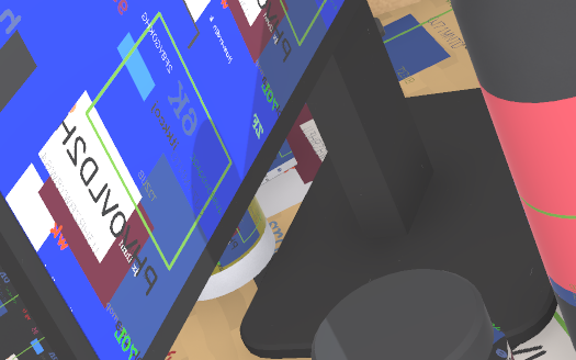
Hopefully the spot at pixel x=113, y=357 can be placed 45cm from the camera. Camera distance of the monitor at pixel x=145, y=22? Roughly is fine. About 55cm
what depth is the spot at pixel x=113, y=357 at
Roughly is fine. About 51cm
